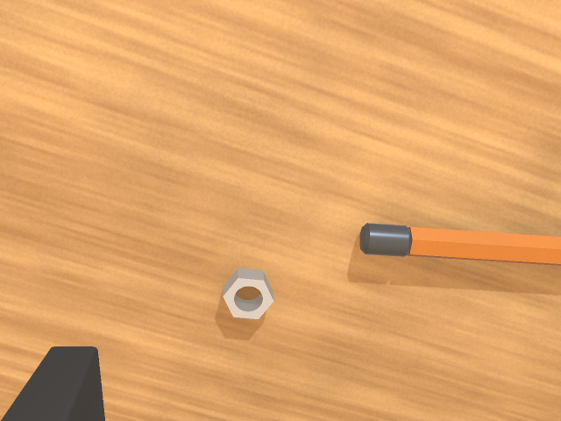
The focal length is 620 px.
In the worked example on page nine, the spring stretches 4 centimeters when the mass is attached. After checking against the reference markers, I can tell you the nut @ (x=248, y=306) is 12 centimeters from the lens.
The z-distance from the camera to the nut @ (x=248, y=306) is 12 centimeters.
